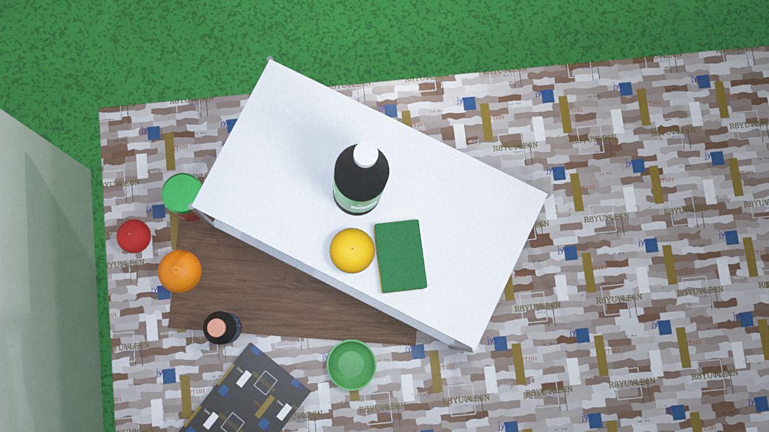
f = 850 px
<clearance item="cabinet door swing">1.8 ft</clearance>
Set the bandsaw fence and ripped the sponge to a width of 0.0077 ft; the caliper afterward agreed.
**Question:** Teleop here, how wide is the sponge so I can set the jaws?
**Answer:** About 0.2 ft, going by the photo. Is 0.0077 ft a typo?

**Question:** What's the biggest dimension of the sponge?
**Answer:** 0.3 ft

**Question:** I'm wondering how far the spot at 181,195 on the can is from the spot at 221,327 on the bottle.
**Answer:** 0.8 ft

